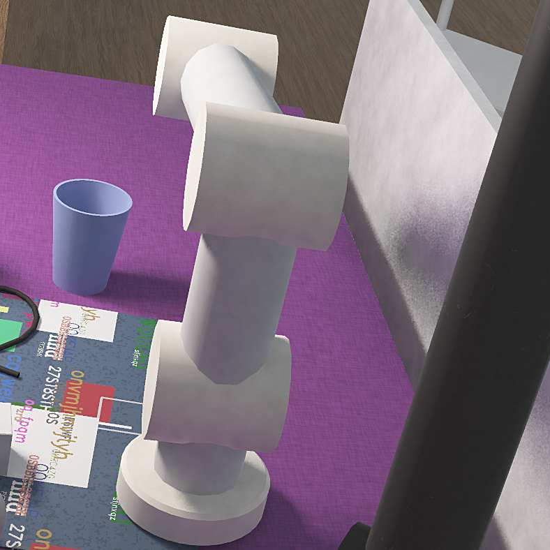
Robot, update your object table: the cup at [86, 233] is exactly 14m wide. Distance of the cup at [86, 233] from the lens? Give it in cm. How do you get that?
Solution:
14m can't be right, so I'll go by the picture.
Real span ≈ 7.0 cm
Edges: (53, 236), (122, 237)
Span in pixels = √((122 − 53)² + (237 − 236)²) = 69 px
Focal length ≈ 1340 px
Distance = focal length × real span ÷ span in pixels = 1340 × 7.0 ÷ 69 = 135.9 cm
